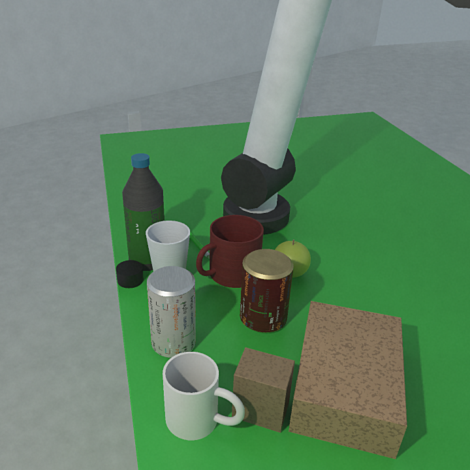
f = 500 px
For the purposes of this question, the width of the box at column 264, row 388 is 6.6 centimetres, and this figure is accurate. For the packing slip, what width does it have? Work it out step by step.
Actual size ≈ 6.6 cm, as given
Answer: 6.6 cm
